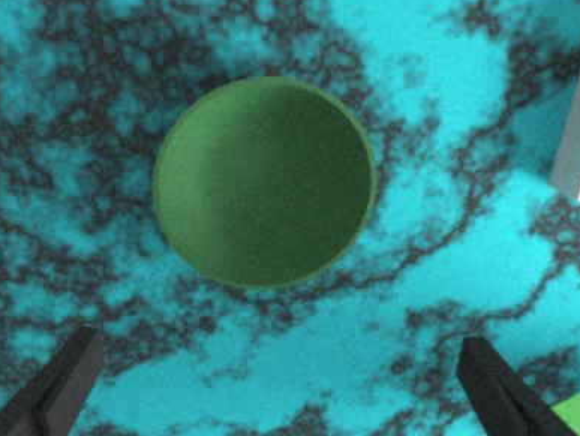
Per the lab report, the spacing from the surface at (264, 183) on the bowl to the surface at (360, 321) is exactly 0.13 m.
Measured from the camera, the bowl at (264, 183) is 0.29 m away.
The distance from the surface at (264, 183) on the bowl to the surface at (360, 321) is 0.13 m.
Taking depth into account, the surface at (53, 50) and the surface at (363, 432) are 0.36 m apart.
